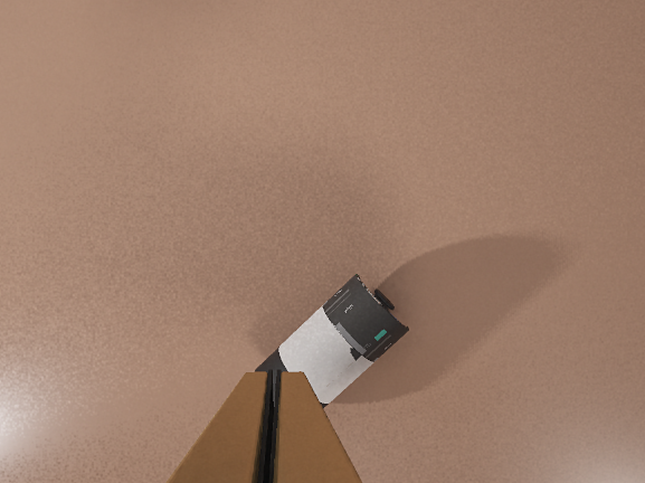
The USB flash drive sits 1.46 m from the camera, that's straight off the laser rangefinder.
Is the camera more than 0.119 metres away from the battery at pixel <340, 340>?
Yes.
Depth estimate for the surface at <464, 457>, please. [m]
Roughly 0.156 metres.
